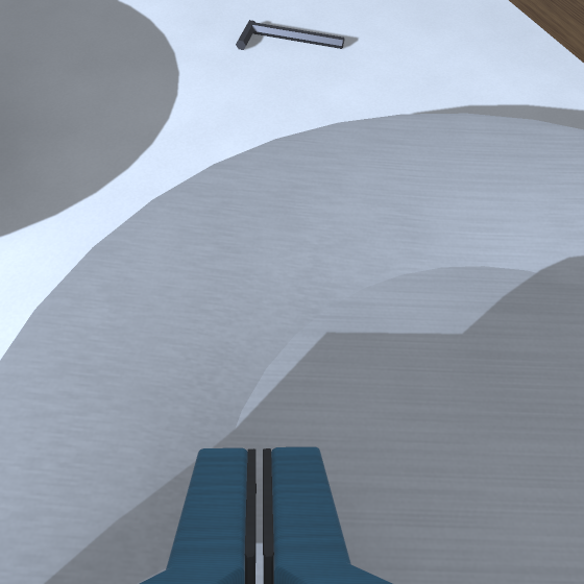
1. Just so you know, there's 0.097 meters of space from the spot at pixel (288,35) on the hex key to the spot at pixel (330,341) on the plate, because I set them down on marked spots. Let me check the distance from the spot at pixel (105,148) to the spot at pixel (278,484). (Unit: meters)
0.09 meters.
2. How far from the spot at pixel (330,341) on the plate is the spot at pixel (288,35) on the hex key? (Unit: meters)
0.097 meters.
